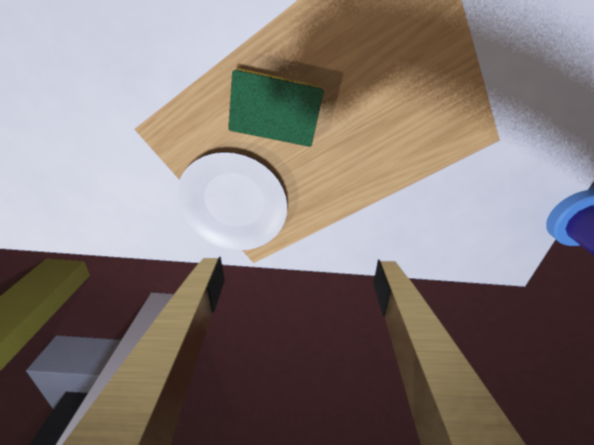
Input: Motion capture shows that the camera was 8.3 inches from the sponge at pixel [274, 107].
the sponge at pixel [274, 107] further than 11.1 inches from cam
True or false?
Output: False
